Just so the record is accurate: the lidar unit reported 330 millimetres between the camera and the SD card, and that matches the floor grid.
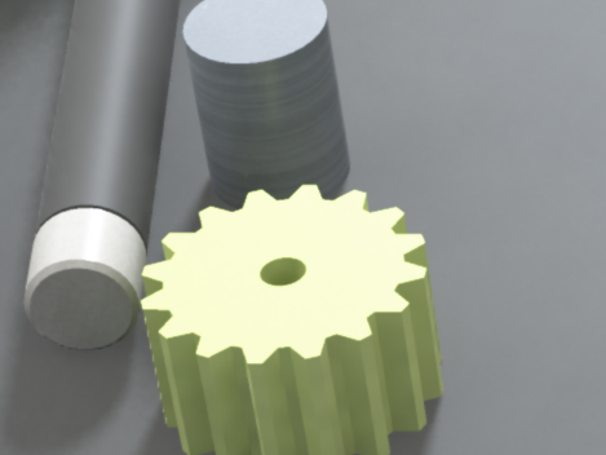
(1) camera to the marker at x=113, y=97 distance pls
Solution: Around 598 millimetres.
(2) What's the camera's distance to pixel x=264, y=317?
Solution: 538 millimetres.
